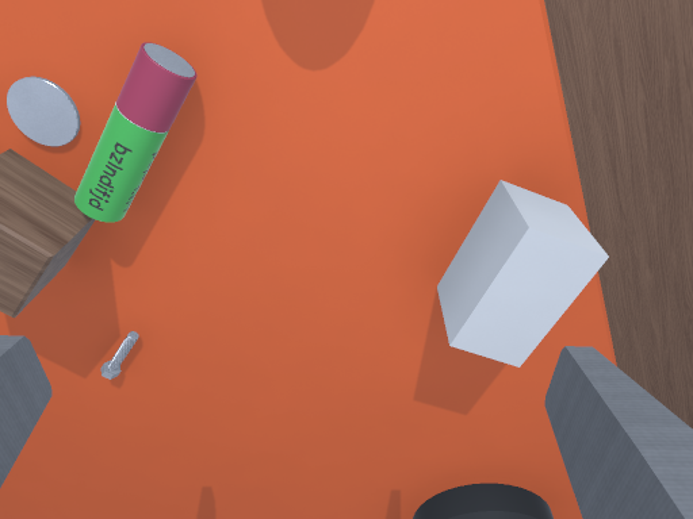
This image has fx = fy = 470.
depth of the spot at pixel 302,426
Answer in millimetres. Roughly 263 millimeters.
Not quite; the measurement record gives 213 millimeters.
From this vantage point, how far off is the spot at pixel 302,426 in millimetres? It's 213 millimeters, as stated.
